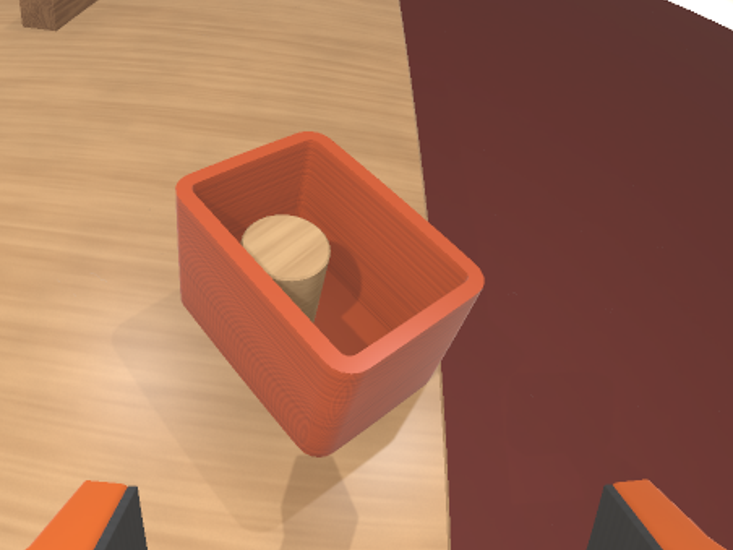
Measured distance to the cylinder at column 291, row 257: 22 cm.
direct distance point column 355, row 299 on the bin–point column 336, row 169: 6.9 cm
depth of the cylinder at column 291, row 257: 22 cm
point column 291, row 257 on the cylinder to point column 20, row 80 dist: 30.6 cm
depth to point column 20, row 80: 36.8 cm
